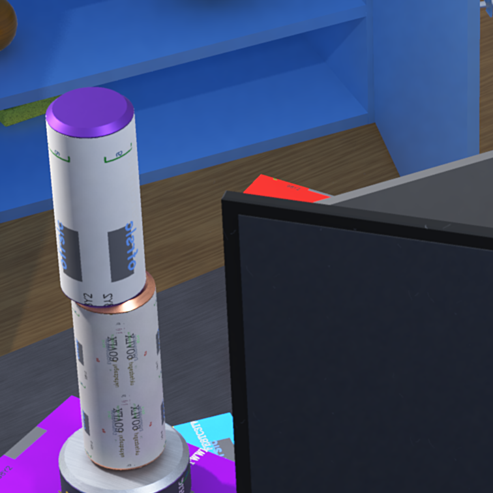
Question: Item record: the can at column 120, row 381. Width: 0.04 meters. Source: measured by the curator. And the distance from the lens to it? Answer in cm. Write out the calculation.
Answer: Actual size ≈ 4.0 cm (your figure)
Edge pixels: (78, 375), (161, 368)
Size in the image = sqrt((161 - 78)^2 + (375 - 368)^2) = 83 px
Focal length ≈ 3200 px
Distance = focal length * actual size / size in the image = 3200 * 4.0 / 83 = 154.2 cm
